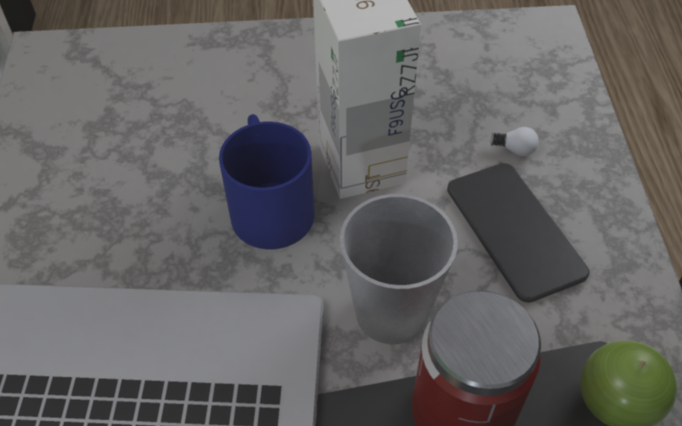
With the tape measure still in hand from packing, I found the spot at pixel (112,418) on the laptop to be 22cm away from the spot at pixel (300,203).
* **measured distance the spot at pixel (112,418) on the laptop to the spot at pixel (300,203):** 22cm
